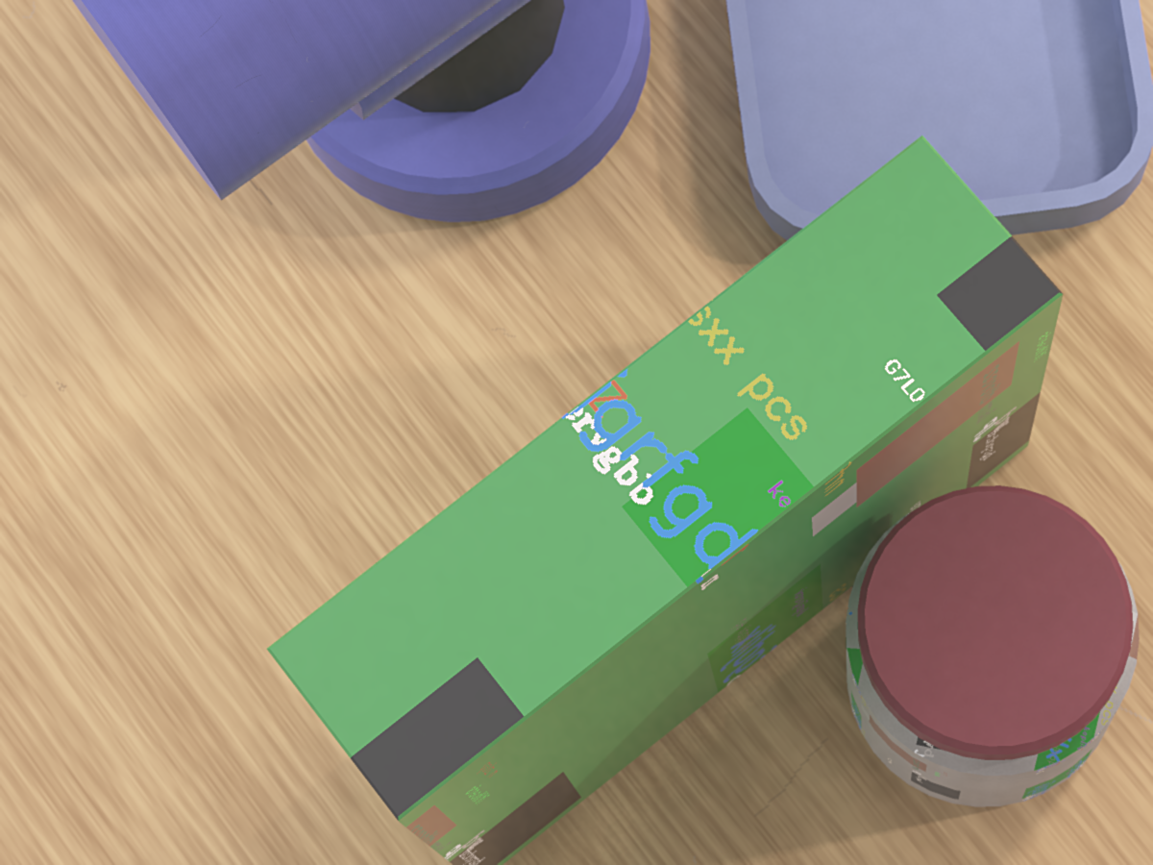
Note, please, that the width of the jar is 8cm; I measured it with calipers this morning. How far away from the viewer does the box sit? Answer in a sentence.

The box has a depth from the camera of 75.2cm.

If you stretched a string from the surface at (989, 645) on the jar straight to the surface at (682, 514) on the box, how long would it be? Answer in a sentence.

A straight line from the surface at (989, 645) on the jar to the surface at (682, 514) on the box would be 10.6cm long.

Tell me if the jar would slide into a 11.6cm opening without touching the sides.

Yes

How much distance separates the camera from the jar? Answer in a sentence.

The jar sits 80.5cm from the camera.

